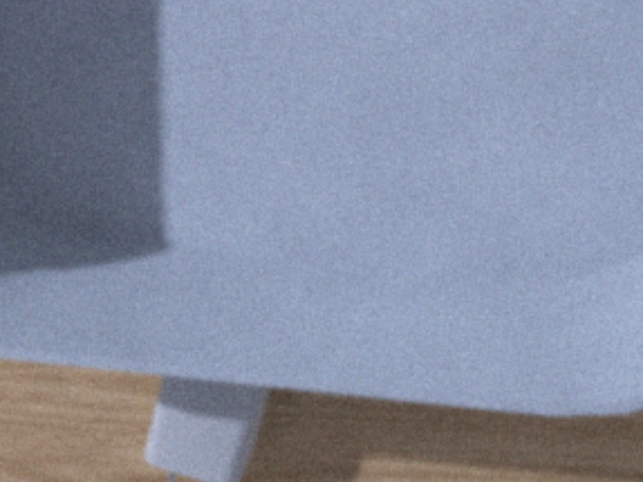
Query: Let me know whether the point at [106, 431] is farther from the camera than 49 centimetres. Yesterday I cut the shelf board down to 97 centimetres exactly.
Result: no
